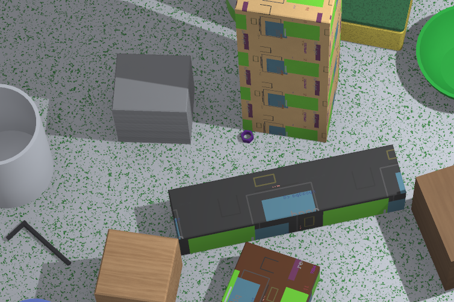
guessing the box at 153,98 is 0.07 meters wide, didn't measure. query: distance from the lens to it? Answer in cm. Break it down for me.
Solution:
Real span ~ 6.6 cm
Edge pixels: (112, 97), (193, 99)
Span in pixels = sqrt((193 - 112)**2 + (99 - 97)**2) = 81 px
Focal length ~ 1660 px
Distance = focal length * real span / span in pixels = 1660 * 6.6 / 81 = 135.3 cm
